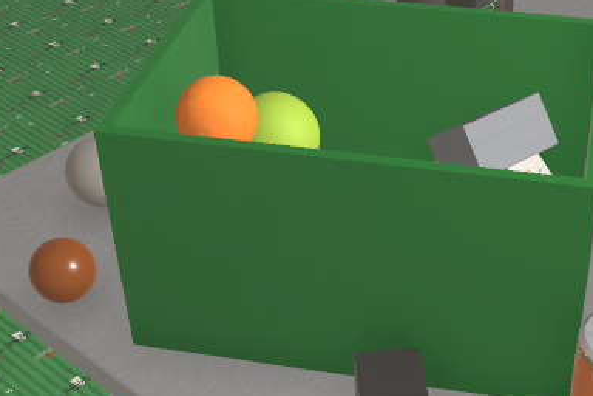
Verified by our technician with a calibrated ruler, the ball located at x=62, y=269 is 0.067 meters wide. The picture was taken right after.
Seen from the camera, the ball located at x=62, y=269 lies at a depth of 1.143 meters.
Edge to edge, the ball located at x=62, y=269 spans 0.067 meters.
